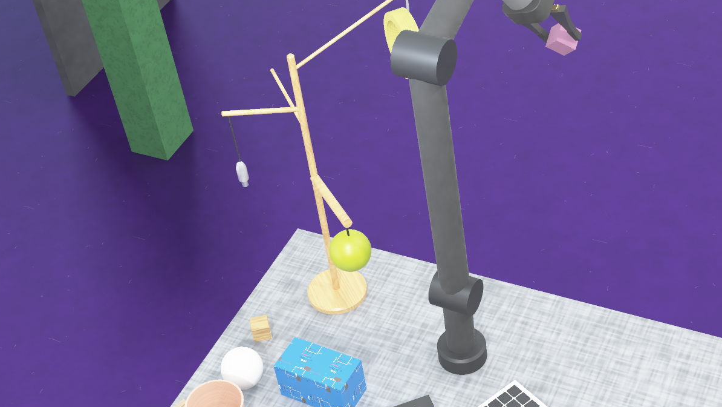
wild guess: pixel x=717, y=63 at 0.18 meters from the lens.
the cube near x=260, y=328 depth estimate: 1.95 meters.
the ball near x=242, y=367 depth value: 1.85 meters.
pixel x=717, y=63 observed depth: 3.54 meters.
